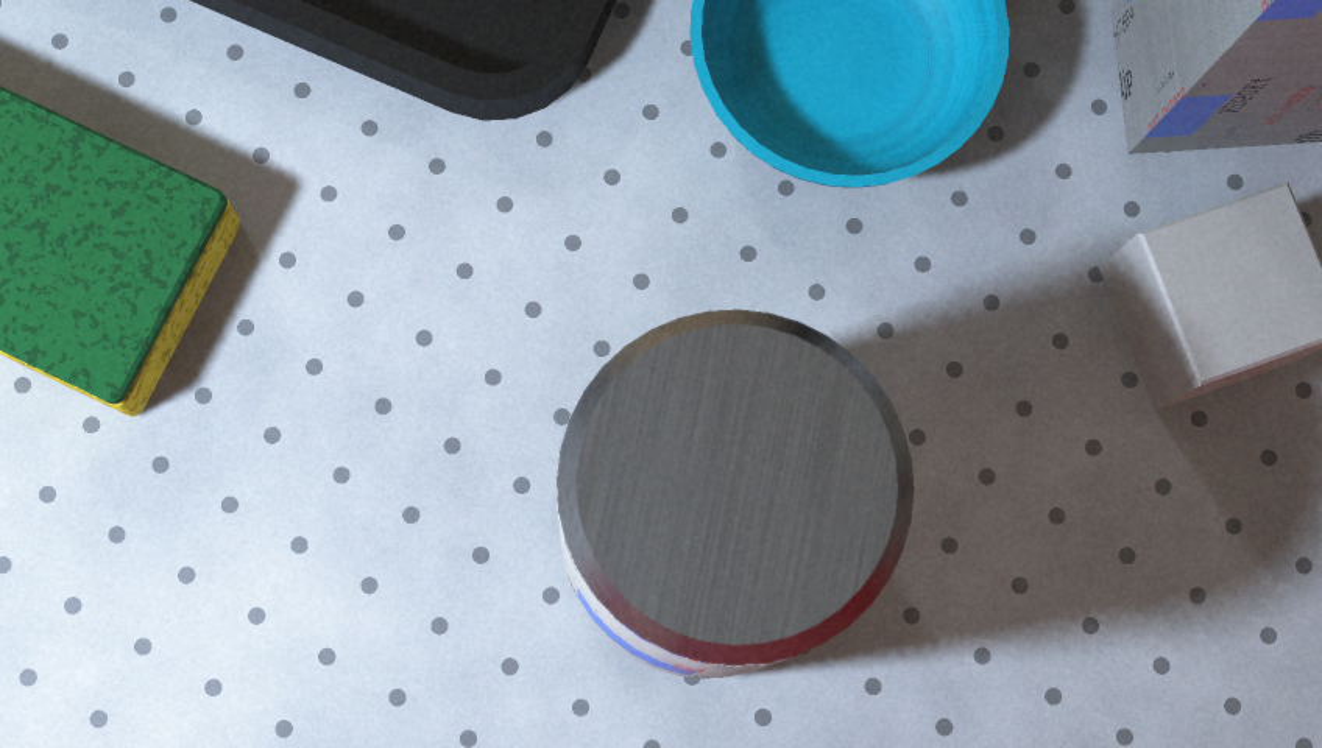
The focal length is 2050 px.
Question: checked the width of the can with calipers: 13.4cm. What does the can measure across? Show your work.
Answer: Actual size ≈ 13.4 cm (given)
So the width is 13.4 cm.
